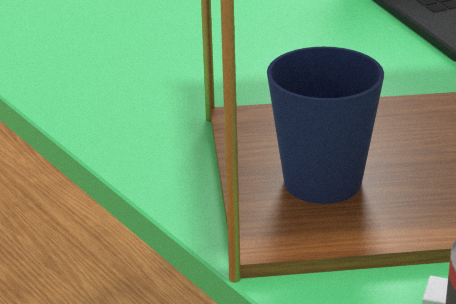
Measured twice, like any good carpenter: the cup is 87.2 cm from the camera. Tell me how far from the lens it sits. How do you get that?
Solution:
Distance from the camera = 87.2 cm (your figure)
So the depth is 87.2 cm.
